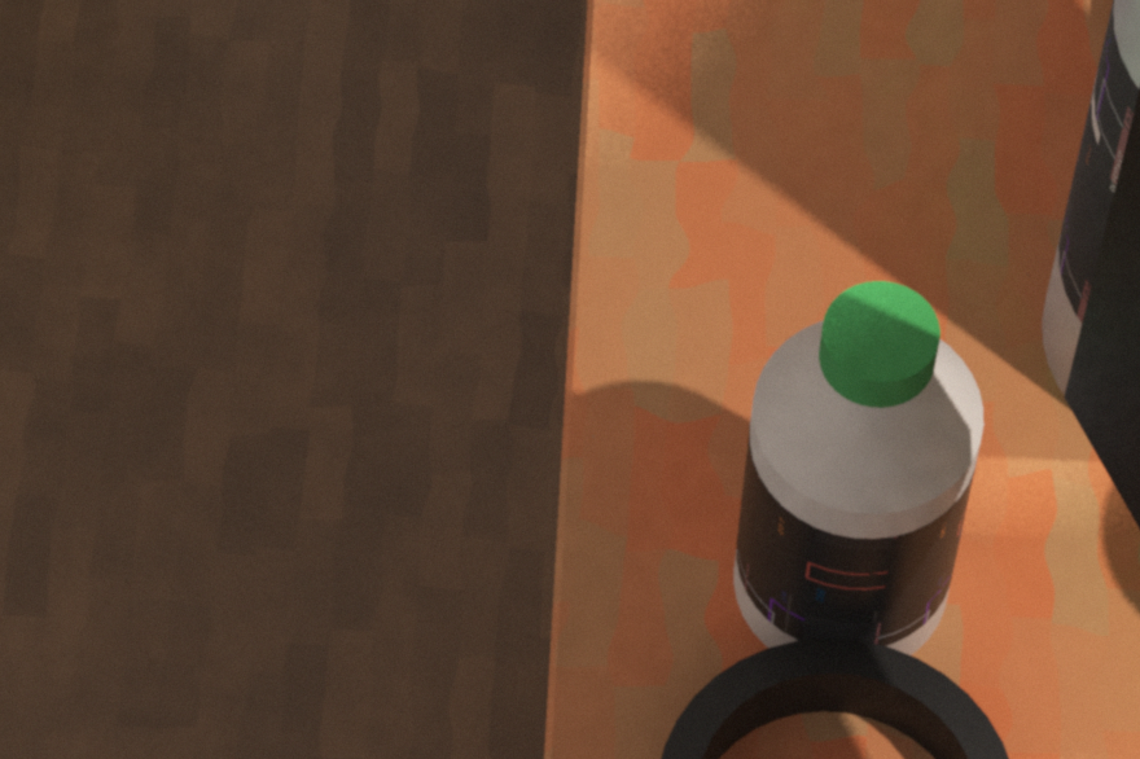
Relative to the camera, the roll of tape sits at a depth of 111.3 cm.
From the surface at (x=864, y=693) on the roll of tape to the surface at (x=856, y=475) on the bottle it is 9.1 cm.
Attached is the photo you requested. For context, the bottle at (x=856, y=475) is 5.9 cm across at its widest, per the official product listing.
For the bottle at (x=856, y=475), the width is 5.9 cm.
